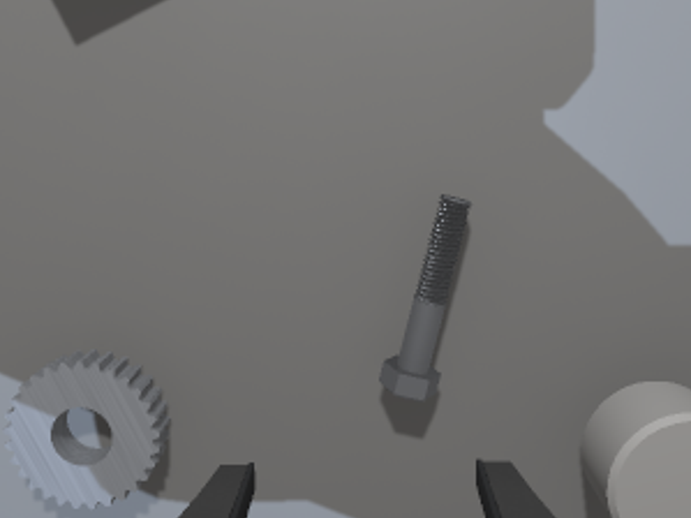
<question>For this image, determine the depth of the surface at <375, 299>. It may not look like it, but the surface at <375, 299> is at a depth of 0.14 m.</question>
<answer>0.14 m</answer>
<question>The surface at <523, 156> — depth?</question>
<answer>0.133 m</answer>
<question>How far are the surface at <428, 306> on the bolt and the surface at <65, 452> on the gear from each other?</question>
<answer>0.083 m</answer>
